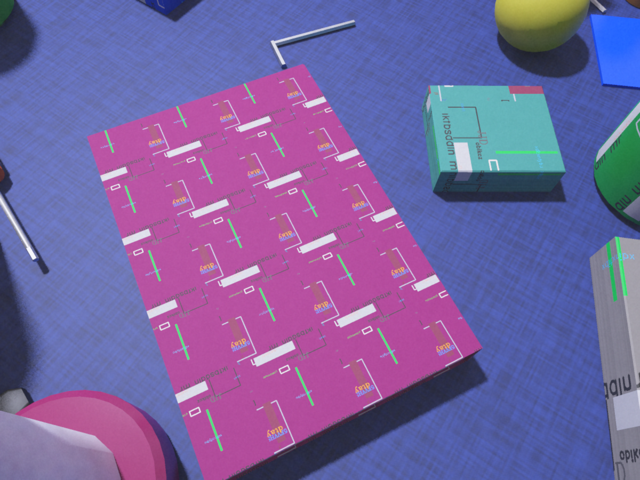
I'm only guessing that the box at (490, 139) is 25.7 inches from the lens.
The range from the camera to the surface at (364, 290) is 11.4 inches.
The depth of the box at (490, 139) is 13.6 inches.
